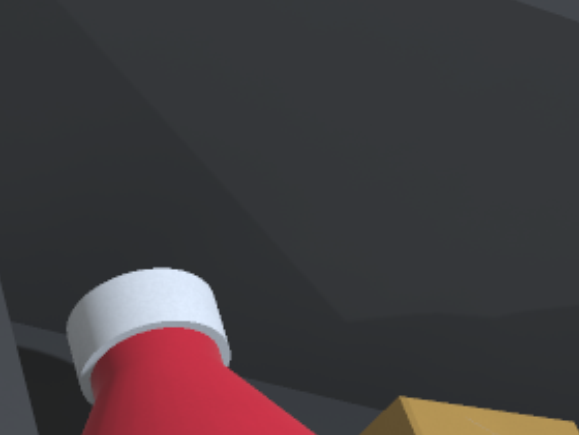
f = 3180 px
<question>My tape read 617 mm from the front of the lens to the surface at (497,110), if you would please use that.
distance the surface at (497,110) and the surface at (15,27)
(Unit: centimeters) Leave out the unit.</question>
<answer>10.4</answer>
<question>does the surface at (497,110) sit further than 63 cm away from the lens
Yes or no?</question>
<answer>No.</answer>
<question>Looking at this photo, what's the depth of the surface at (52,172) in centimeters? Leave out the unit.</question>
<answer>59.8</answer>
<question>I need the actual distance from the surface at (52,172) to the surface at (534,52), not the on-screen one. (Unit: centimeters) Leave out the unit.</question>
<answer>9.4</answer>
